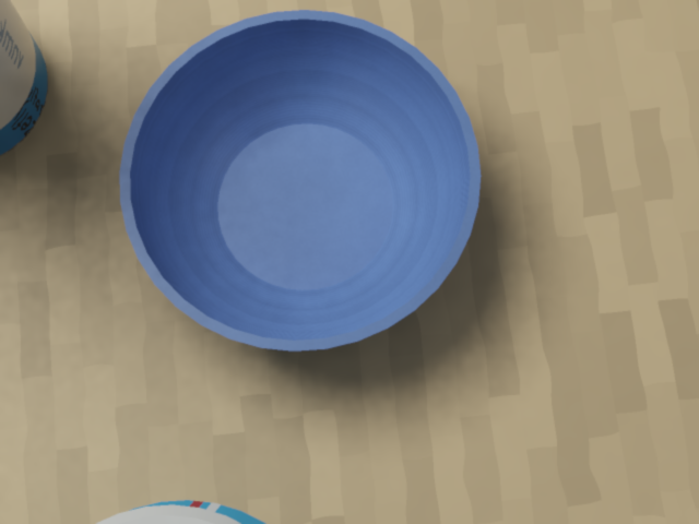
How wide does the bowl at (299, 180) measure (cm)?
10.2 cm
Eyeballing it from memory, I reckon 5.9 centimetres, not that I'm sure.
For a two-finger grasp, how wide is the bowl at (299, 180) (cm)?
10.2 cm
